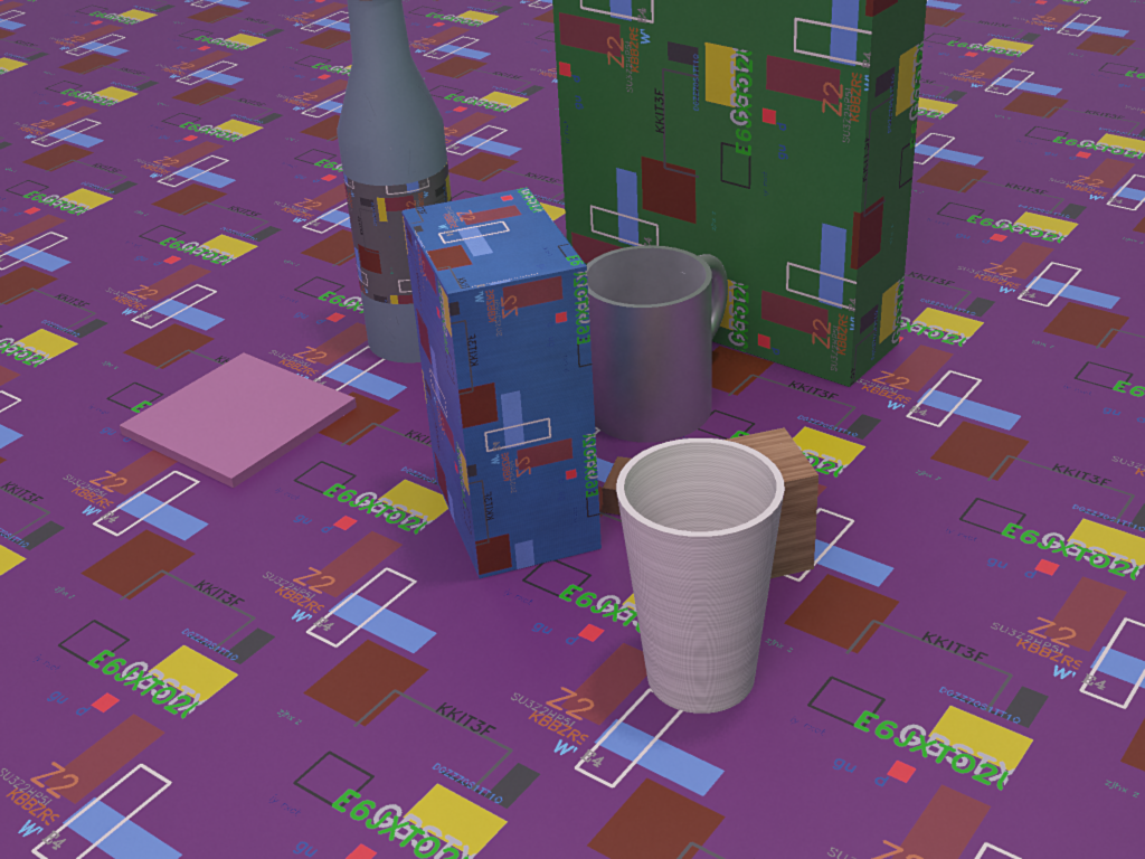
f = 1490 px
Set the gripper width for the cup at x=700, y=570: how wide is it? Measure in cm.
The cup at x=700, y=570 measures 5.8 centimetres across.
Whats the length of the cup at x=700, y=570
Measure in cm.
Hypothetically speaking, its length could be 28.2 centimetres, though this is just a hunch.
The overall length of the cup at x=700, y=570 works out to 11.5 centimetres.
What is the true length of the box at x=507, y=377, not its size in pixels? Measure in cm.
The span of the box at x=507, y=377 along its longest direction is 17.8 centimetres.
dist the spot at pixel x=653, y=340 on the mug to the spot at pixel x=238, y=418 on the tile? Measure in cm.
In the real scene, the spot at pixel x=653, y=340 on the mug and the spot at pixel x=238, y=418 on the tile are separated by 24.2 centimetres, point to point.
